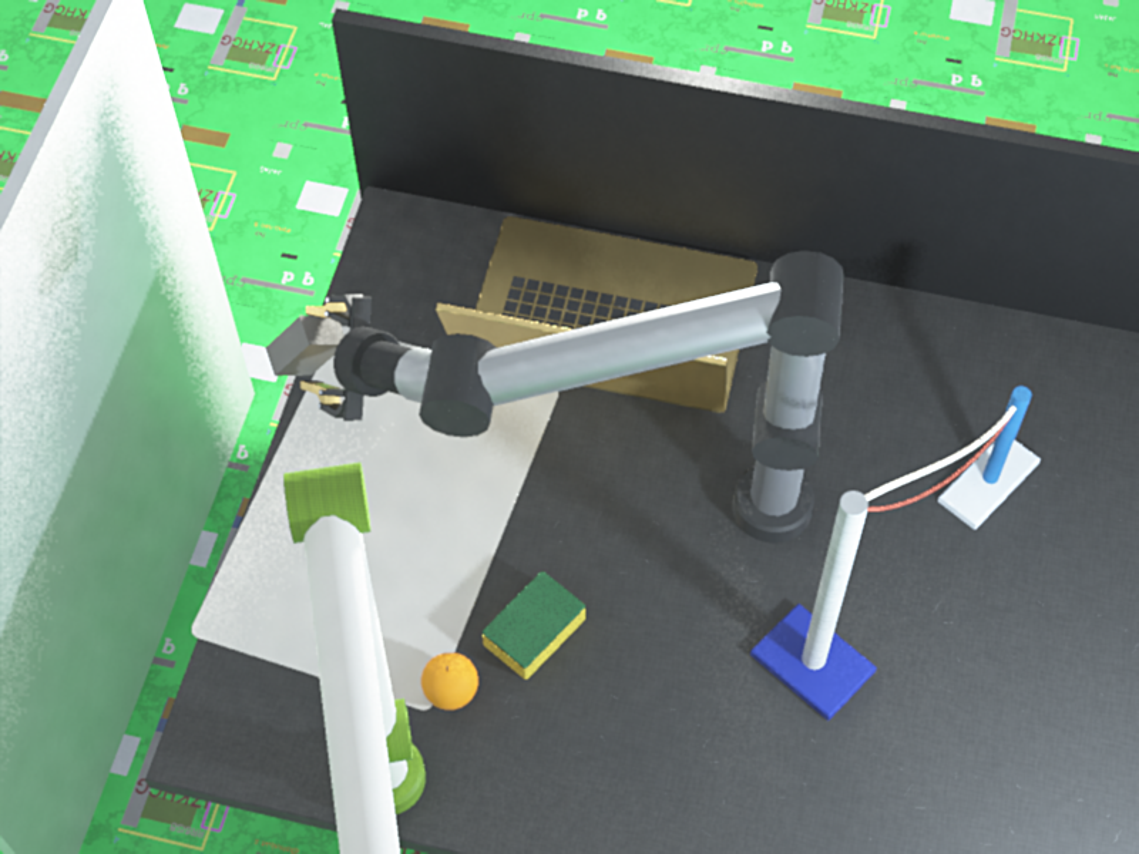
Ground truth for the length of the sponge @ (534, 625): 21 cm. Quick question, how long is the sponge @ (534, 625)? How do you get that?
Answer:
True span: about 21.0 cm (given)
Answer: 21.0 cm
